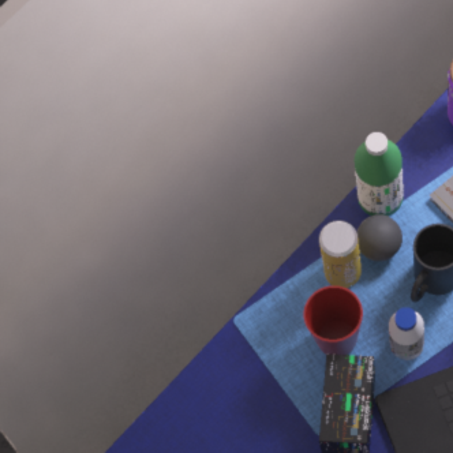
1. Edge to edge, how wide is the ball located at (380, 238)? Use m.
It measures about 0.06 m.
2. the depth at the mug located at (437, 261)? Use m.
I'd estimate 2.67 m.
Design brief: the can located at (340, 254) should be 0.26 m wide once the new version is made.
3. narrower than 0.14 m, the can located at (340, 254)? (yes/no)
Yes
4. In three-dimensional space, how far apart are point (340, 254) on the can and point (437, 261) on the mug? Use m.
It's about 0.19 m.
